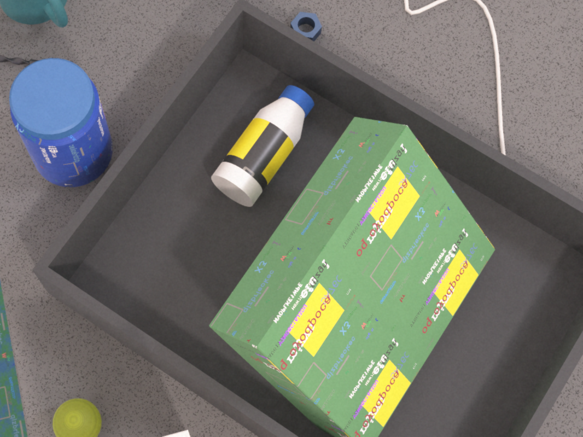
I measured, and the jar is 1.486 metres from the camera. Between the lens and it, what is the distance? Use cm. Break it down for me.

Depth: about 148.6 cm (given)
Answer: 148.6 cm
